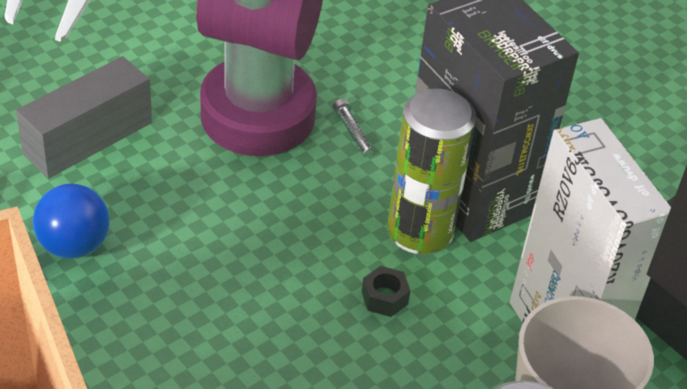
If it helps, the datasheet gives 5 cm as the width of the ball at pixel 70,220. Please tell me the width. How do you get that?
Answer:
Physical span ≈ 5.0 cm (as stated)
No estimate is needed, so the answer is 5.0 cm.
